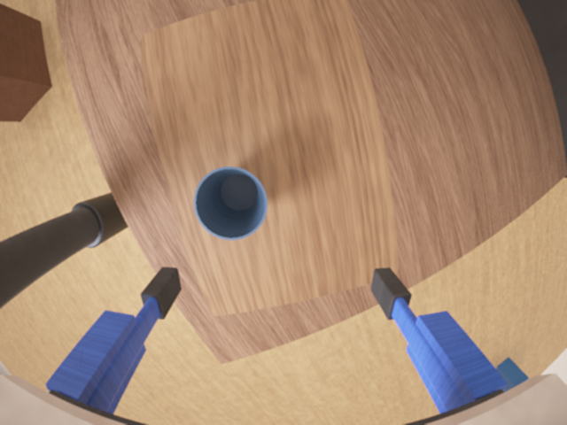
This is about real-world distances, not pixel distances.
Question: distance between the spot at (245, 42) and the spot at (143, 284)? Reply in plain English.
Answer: They're about 1503 mm apart.

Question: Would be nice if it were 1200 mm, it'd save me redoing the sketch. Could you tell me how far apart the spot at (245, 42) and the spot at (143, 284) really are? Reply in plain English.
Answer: I'd say 1503 mm.

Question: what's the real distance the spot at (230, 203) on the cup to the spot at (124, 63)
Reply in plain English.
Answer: ~320 mm

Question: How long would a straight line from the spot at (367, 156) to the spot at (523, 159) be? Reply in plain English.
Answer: Approximately 418 mm.

